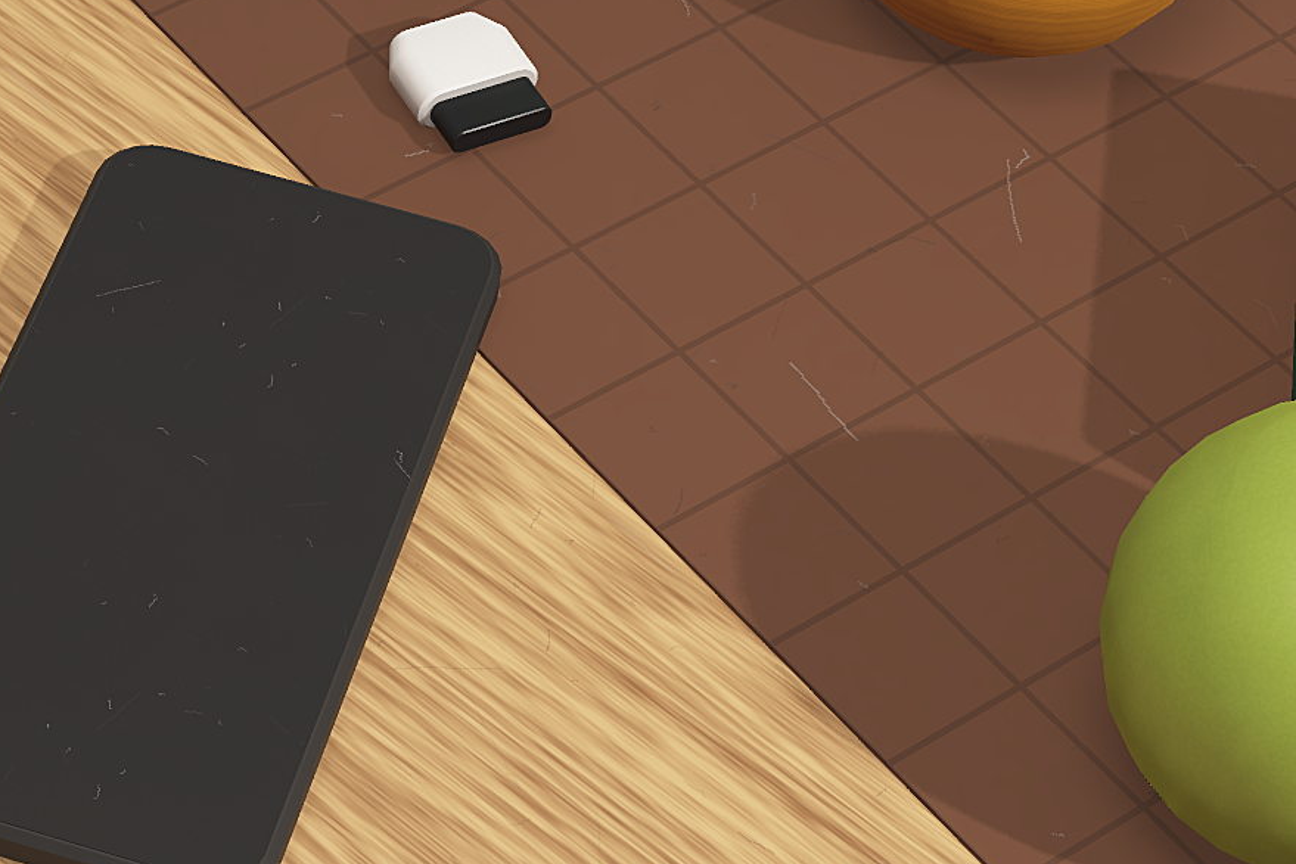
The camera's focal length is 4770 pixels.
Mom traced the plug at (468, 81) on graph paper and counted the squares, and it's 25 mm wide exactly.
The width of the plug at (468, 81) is 25 mm.
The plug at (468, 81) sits 884 mm from the camera.
